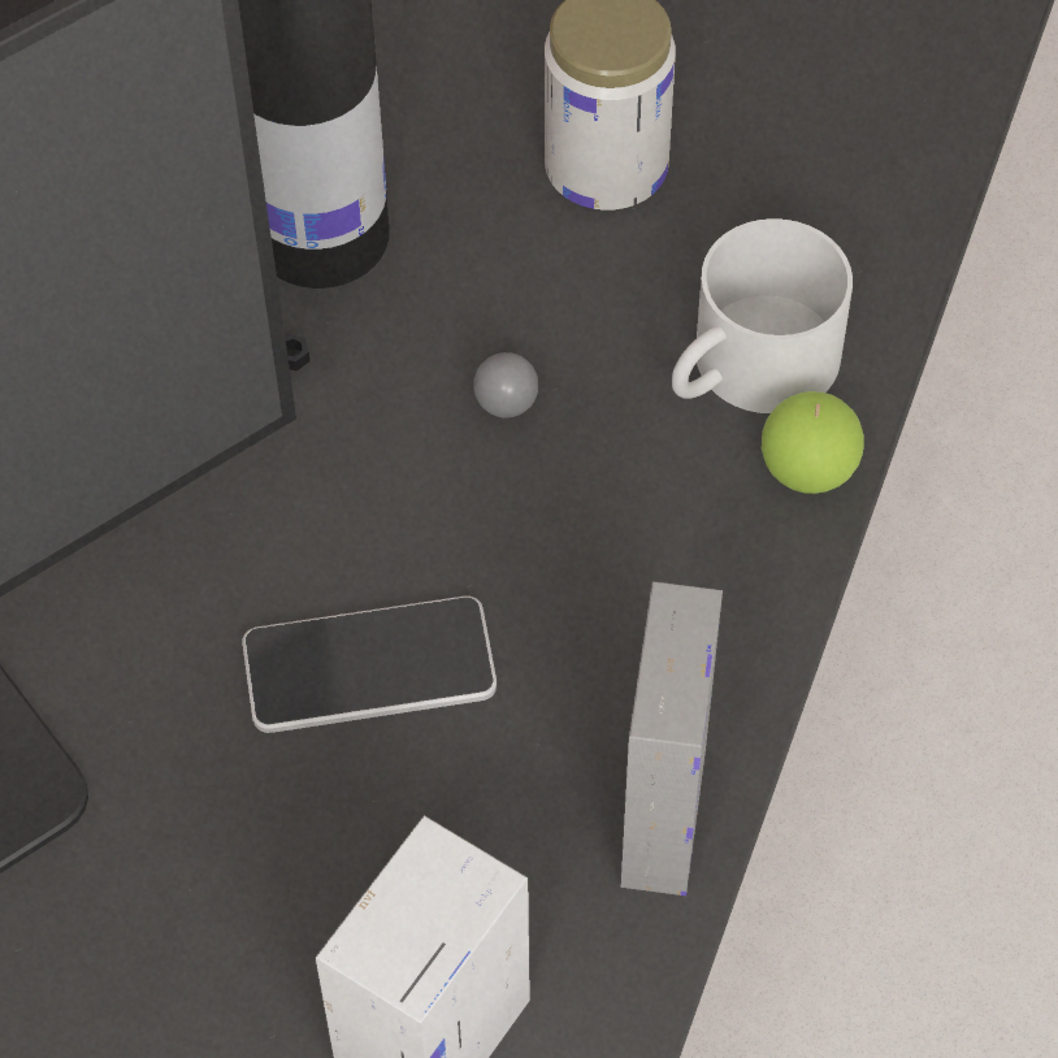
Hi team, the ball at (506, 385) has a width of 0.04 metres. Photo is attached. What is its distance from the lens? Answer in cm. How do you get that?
Actual size ≈ 4.0 cm (given)
Endpoints: (473, 384), (537, 384)
Apparent size = 537 - 473 = 64 px
Focal length ≈ 2720 px
Depth = focal length * actual size / apparent size = 2720 * 4.0 / 64 = 170.0 cm
